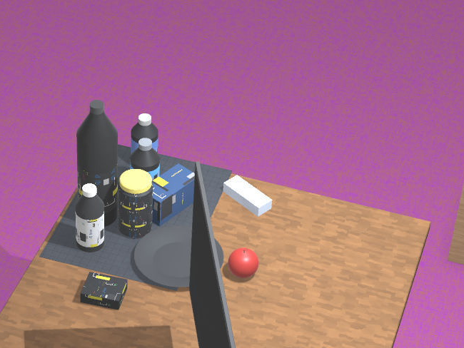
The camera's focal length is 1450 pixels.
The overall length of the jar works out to 0.15m.
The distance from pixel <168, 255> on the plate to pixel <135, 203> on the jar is 0.14m.
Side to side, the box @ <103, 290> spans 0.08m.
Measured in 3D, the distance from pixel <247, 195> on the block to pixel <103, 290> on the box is 0.4m.
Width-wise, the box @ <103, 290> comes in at 0.08m.
